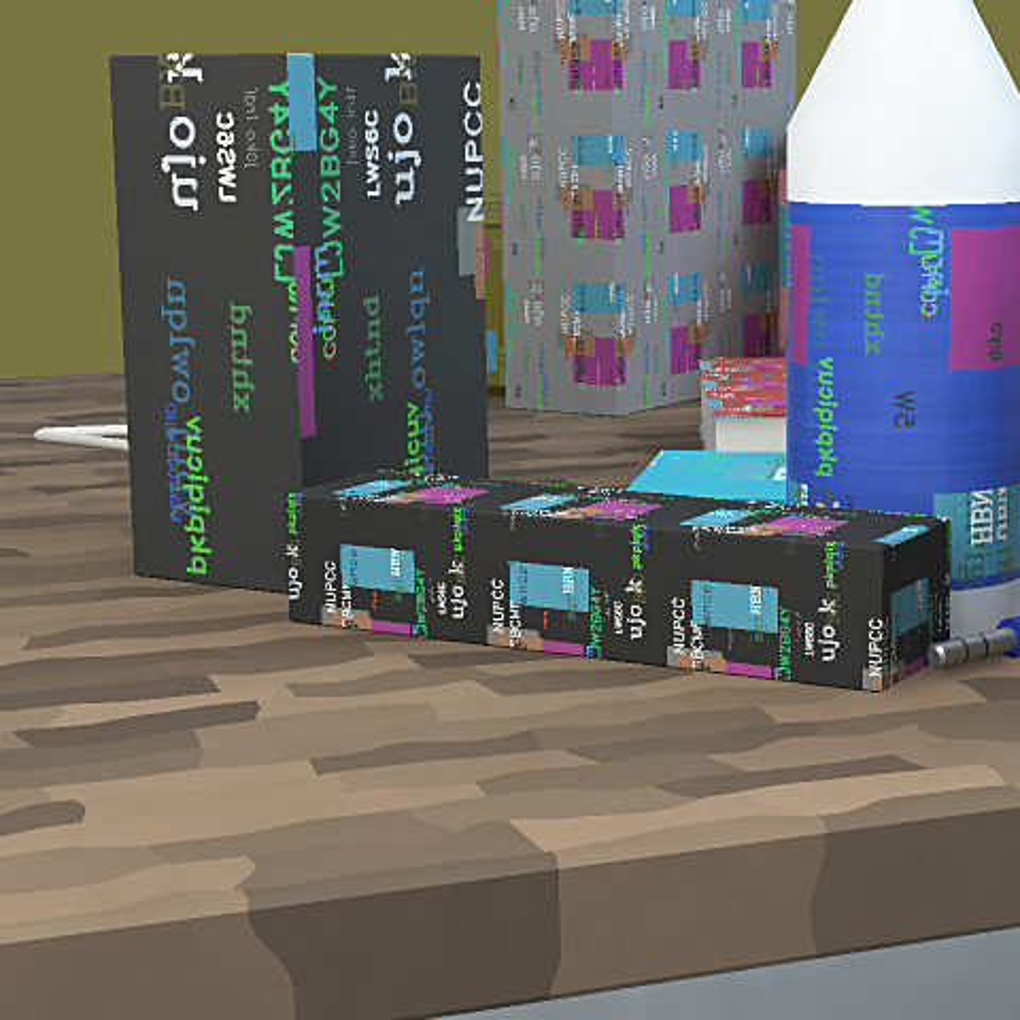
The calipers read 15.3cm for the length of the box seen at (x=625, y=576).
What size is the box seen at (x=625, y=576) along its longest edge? 15.3cm
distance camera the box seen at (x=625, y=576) 50.8cm
